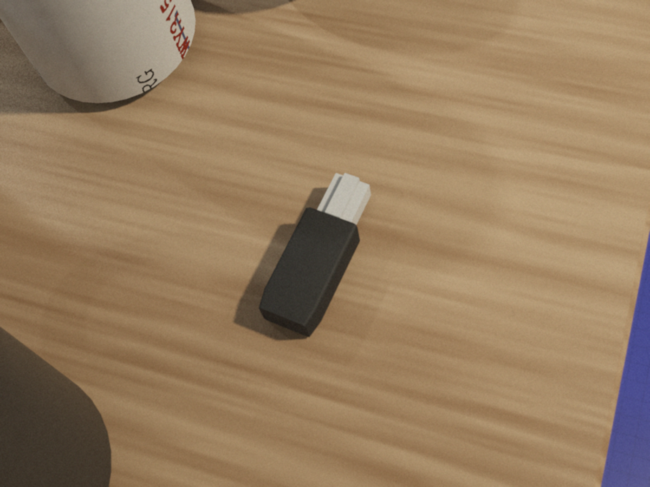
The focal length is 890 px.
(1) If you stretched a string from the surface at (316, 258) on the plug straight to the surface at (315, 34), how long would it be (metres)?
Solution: 0.093 m
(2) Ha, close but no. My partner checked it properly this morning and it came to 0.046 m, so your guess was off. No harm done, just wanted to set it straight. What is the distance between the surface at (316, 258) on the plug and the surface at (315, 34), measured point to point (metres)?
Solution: 0.046 m
